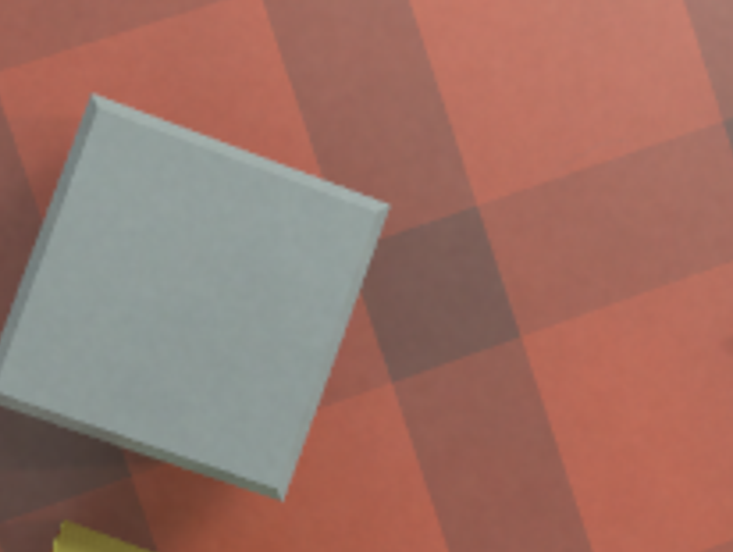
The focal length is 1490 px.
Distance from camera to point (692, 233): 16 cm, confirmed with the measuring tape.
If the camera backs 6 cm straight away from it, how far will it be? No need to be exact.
22 cm

